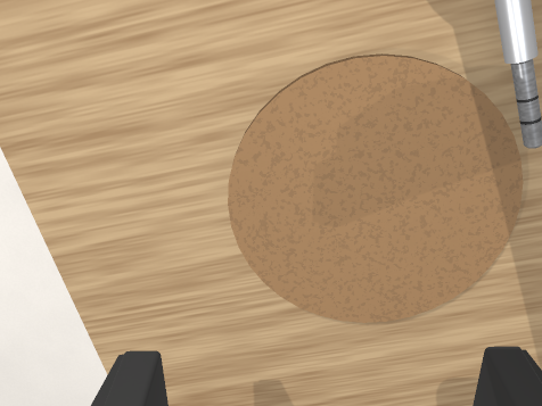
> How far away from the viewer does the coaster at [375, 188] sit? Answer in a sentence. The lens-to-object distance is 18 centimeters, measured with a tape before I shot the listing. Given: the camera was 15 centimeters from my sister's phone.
Along the camera's viewing axis, the coaster at [375, 188] is 18 centimeters out.
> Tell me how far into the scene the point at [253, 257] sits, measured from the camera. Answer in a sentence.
The camera is separated from the point at [253, 257] by 19.5 centimeters.
